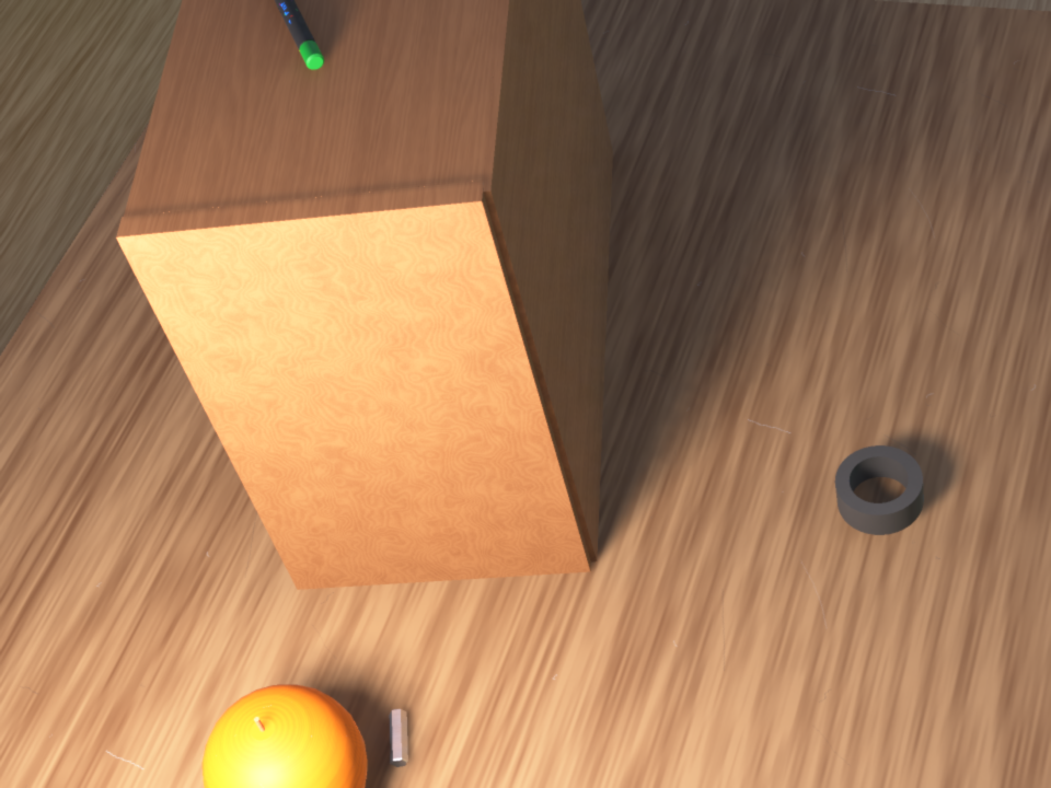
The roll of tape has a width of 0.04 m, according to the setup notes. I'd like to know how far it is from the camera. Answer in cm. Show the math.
Actual size = 4.0 cm (as stated)
Opposite edges: (836, 490), (923, 490)
Apparent size = 923 - 836 = 87 px
Focal length ≈ 1850 px
Distance from the camera = focal length * actual size / apparent size = 1850 * 4.0 / 87 = 85.1 cm
